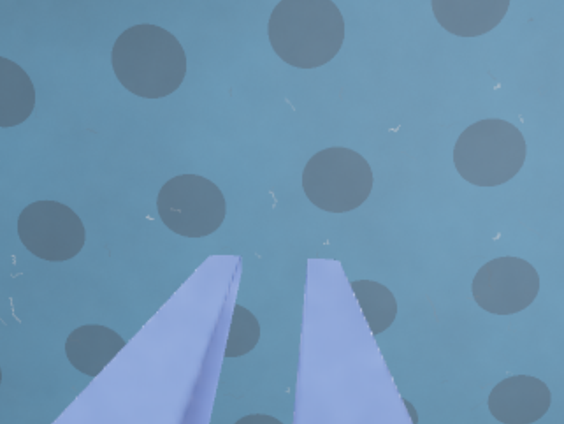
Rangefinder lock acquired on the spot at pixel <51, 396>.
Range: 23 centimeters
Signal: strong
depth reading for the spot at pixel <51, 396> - 23 centimeters
